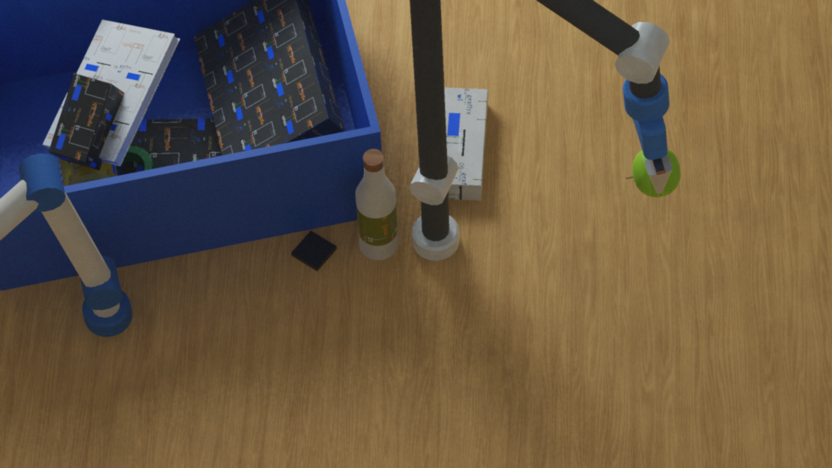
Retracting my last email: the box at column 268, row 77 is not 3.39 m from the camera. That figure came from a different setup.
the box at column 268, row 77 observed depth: 3.86 m
